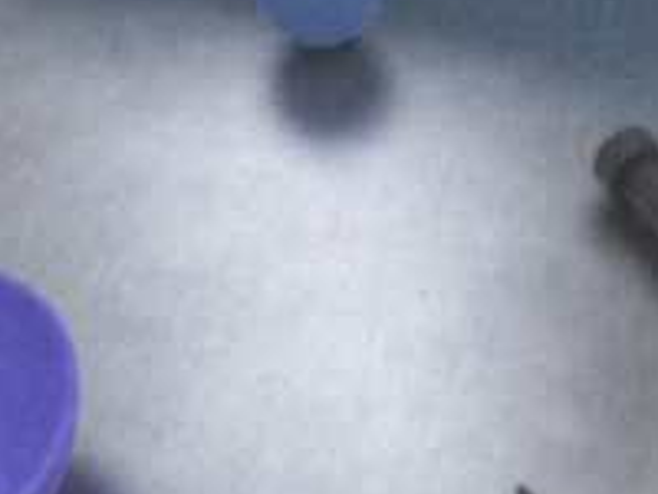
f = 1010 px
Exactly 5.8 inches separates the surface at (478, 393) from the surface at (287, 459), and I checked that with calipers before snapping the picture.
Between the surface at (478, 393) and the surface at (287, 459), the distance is 5.8 inches.
